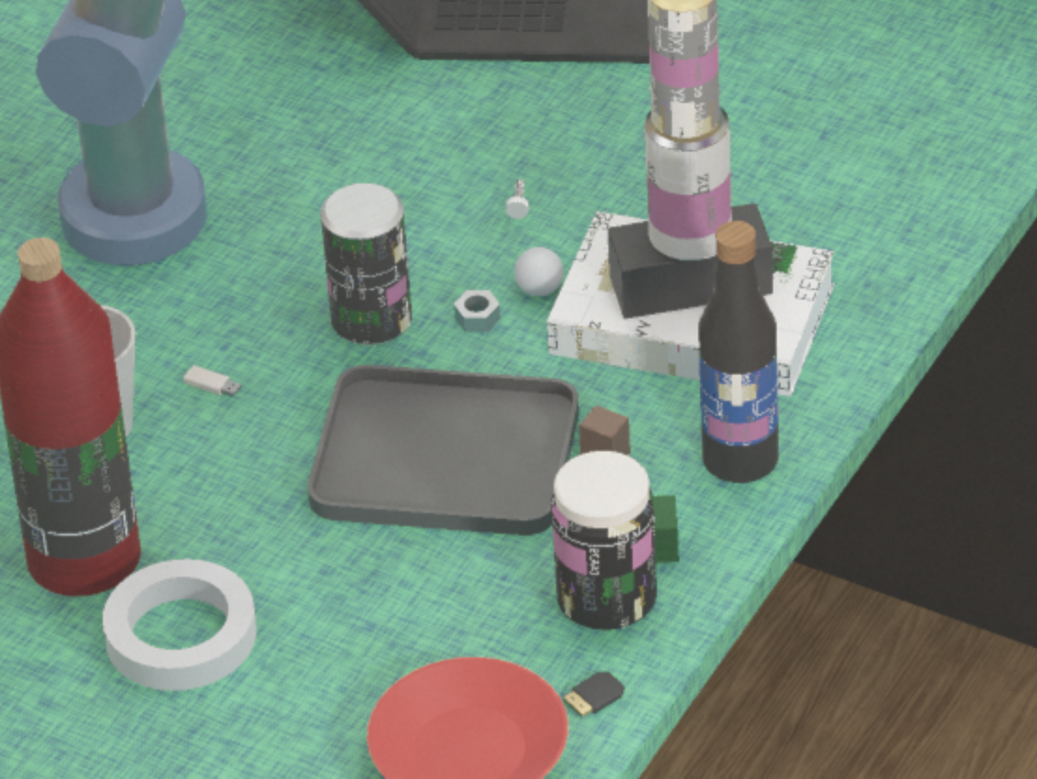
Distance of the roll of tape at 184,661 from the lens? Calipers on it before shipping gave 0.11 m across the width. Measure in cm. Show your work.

Actual size ≈ 11.0 cm (given)
Endpoints: (103, 625), (255, 625)
Apparent size = 255 − 103 = 152 px
Focal length ≈ 4710 px
Distance = focal length × actual size / apparent size = 4710 × 11.0 / 152 = 340.9 cm
